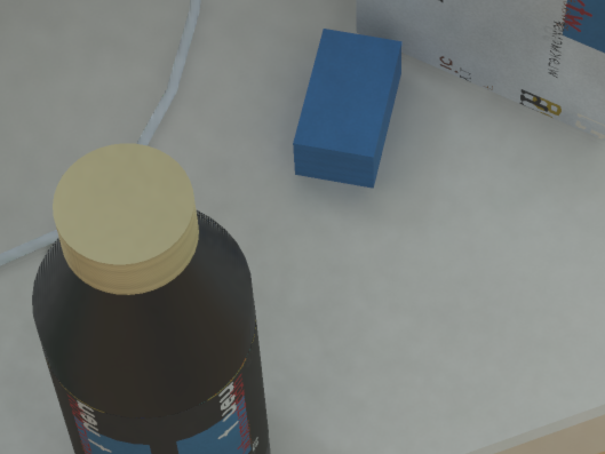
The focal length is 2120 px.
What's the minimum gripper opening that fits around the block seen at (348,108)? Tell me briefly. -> 2.5 cm
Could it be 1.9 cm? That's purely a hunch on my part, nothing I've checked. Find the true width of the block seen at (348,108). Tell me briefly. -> Probably around 2.5 cm.
